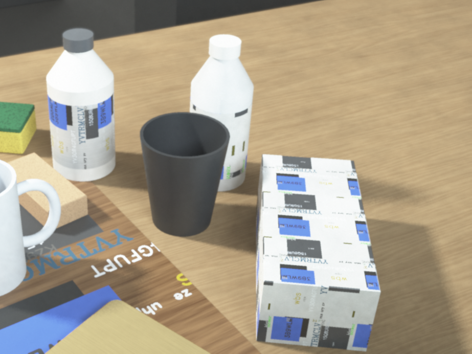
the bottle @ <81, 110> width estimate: 6.6 centimetres
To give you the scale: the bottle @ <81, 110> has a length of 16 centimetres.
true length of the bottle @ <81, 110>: 16 centimetres
